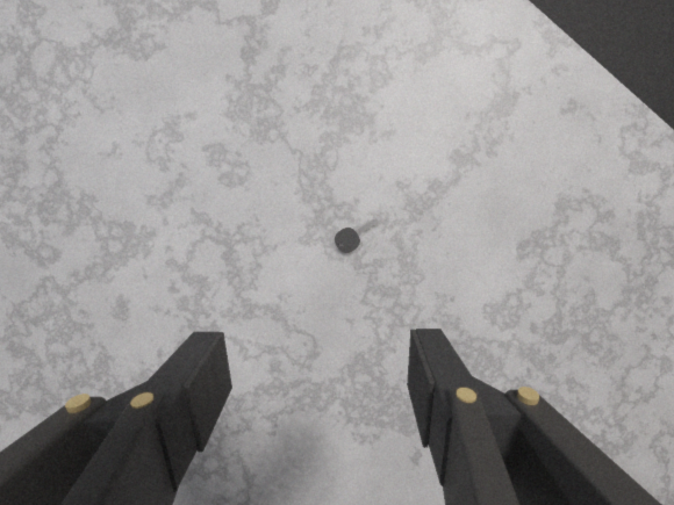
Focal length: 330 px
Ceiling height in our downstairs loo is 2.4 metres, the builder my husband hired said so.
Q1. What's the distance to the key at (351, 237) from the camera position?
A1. 0.293 metres

